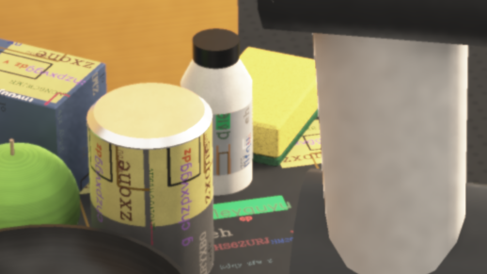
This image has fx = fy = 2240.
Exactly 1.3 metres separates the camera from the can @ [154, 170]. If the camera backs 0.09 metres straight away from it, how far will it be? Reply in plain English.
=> Going by the figure you gave, it's 1.39 metres.
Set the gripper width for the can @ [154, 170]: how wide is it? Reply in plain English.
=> The can @ [154, 170] has a width of 0.07 metres.
